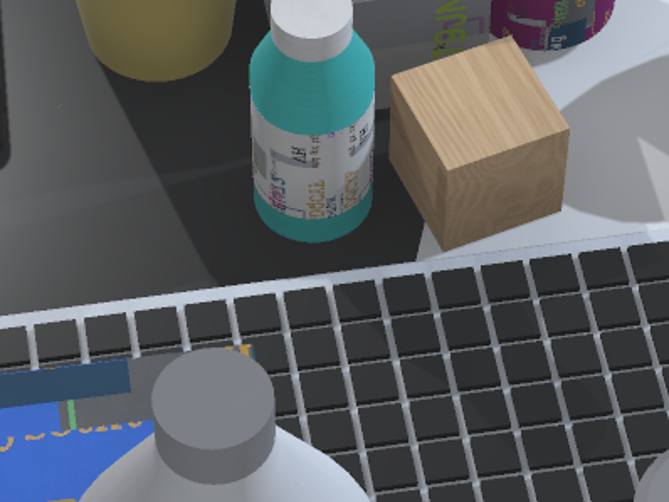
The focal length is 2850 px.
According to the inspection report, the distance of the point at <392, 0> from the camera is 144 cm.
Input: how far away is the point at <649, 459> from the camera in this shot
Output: roughly 134.9 cm
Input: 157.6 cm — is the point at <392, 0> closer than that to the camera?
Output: yep
